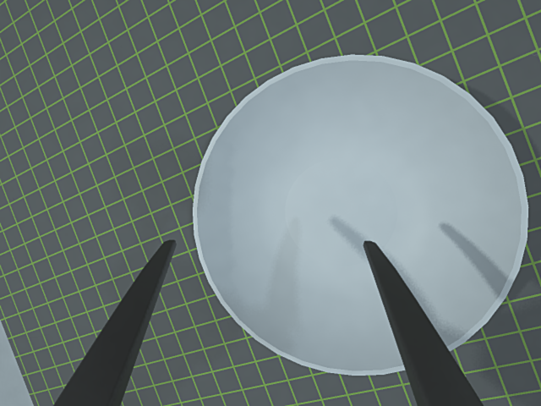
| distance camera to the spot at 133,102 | 9.7 in |
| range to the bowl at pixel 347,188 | 8.2 in |
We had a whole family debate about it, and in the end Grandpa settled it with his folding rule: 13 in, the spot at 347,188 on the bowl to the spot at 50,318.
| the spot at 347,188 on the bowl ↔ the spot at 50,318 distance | 13 in |
